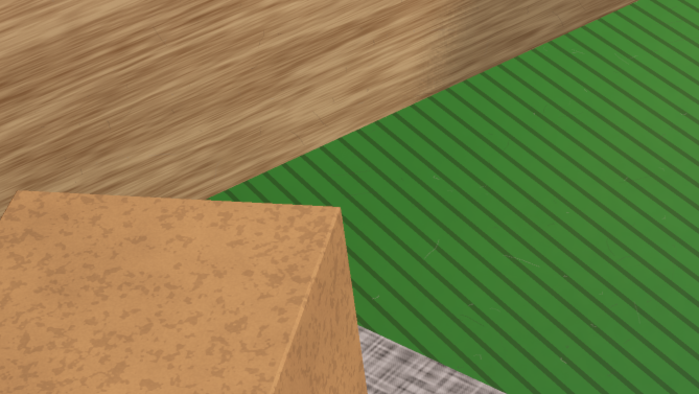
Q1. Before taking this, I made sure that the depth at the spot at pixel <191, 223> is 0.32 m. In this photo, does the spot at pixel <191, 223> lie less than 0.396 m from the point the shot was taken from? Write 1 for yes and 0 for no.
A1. 1

